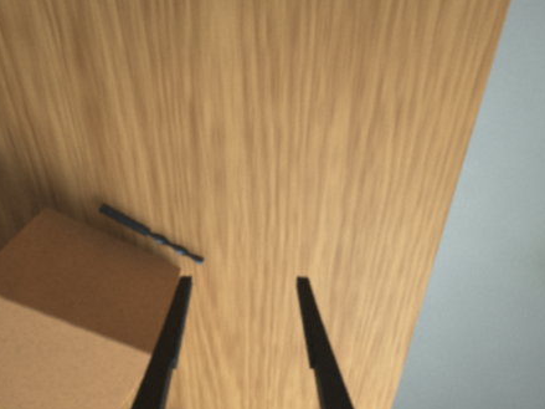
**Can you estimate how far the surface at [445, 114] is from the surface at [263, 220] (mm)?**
131 mm

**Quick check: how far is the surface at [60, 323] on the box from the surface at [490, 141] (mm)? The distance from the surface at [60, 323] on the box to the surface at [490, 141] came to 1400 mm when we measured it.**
1400 mm

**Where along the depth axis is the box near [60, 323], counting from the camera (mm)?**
195 mm

